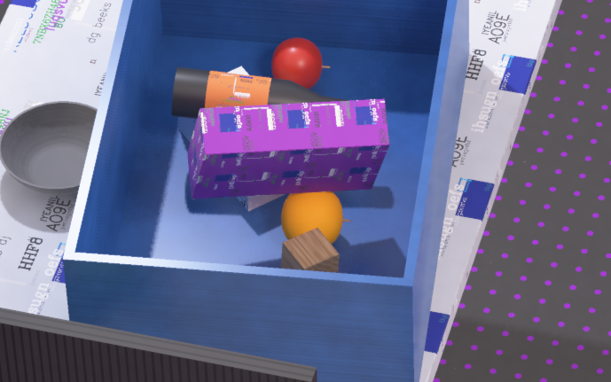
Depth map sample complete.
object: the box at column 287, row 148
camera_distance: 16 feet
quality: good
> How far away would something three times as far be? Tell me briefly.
That comes to 48 feet.
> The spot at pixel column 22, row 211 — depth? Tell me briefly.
16.8 feet.
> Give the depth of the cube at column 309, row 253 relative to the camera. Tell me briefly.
16.1 feet from the camera.
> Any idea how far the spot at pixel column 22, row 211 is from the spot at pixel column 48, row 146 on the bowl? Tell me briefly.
0.3 feet
